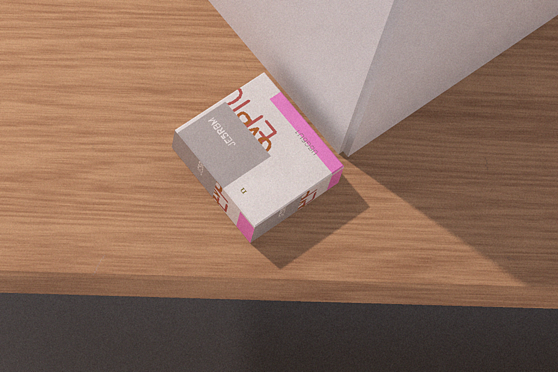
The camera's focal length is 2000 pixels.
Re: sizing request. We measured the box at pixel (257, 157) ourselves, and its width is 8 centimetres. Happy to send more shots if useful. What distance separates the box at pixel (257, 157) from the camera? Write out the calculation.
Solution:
Actual span ≈ 8.0 cm (from the question)
Endpoints: (210, 194), (303, 118)
Span in the image = √((303 - 210)² + (194 - 118)²) = 120 px
Distance from the camera = focal length · actual span / span in the image = 2000 · 8.0 / 120 = 133.3 cm
